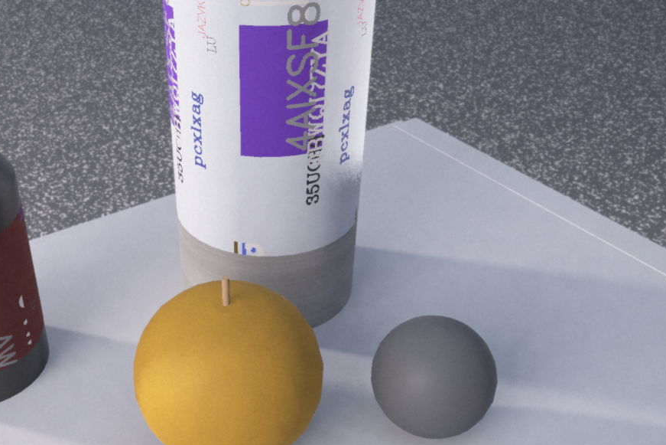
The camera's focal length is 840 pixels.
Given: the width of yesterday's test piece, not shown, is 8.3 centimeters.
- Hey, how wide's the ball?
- Around 4.1 centimeters across.
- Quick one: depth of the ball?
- Roughly 27.3 centimeters from the viewpoint.
